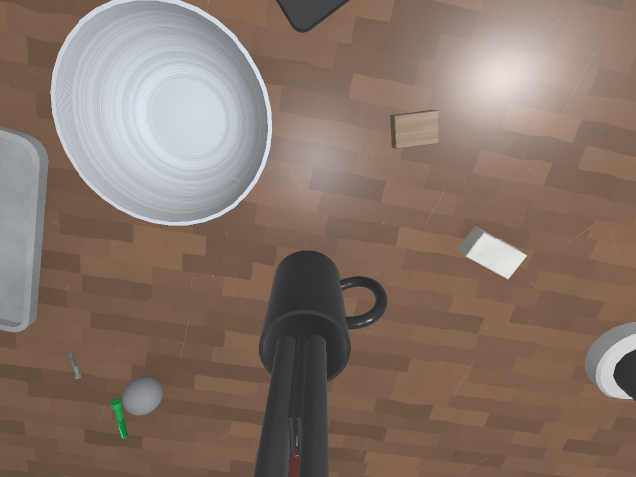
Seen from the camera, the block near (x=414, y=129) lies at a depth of 0.306 meters.
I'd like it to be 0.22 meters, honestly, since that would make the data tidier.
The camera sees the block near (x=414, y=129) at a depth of 0.306 meters.
